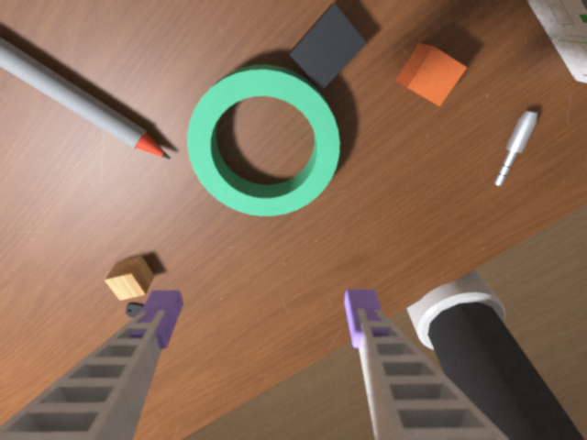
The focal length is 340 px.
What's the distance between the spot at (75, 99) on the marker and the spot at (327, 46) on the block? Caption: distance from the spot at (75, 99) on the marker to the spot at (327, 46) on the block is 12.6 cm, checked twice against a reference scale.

12.6 cm

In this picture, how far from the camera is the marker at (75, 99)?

16.6 cm

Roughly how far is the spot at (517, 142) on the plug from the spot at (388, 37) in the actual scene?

9.4 cm

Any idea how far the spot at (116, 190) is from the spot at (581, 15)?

24.4 cm

